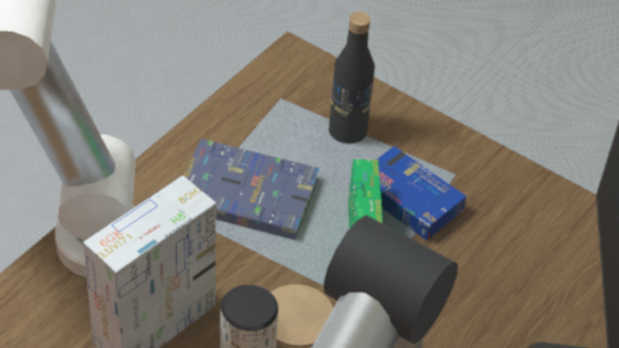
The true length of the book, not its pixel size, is 19 centimetres.
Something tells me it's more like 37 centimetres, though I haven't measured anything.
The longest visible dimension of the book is 19 centimetres.
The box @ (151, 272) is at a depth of 169 centimetres.
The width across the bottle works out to 6 centimetres.
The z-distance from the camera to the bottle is 198 centimetres.
